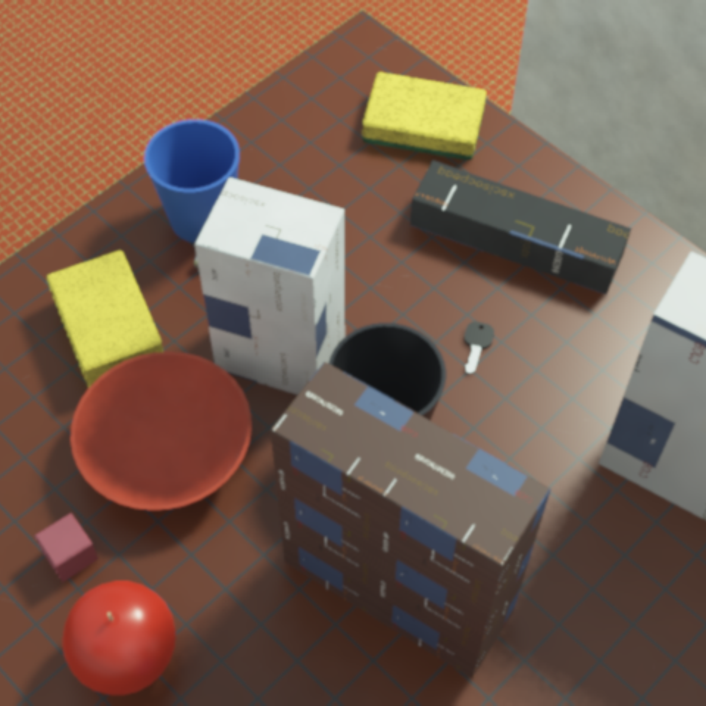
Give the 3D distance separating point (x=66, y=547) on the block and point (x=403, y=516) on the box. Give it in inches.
11.3
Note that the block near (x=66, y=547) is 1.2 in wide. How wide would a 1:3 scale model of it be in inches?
0.4
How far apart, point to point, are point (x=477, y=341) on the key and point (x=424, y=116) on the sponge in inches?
9
